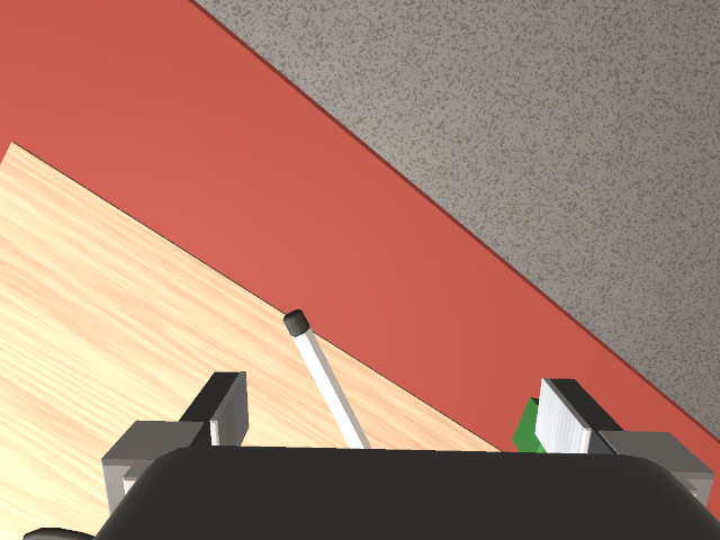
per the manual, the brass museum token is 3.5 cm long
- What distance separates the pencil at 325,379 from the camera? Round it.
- The pencil at 325,379 sits about 21 cm away.
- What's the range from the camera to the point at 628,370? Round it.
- About 22 cm from the camera.
